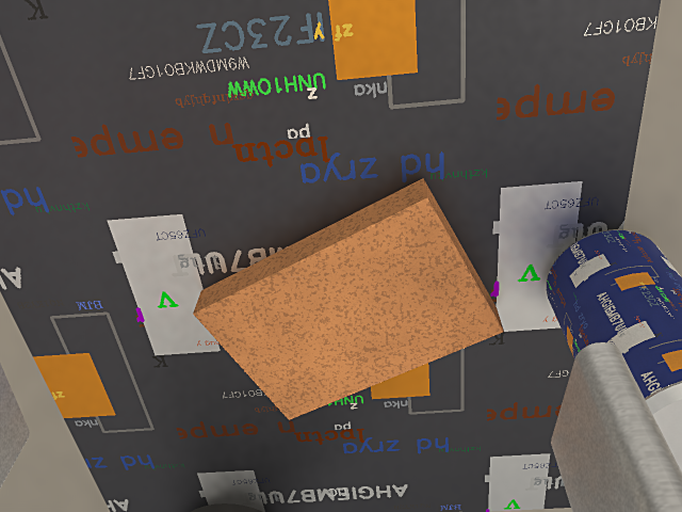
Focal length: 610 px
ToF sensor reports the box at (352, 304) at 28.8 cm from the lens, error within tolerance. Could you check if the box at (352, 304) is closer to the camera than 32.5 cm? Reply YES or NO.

YES

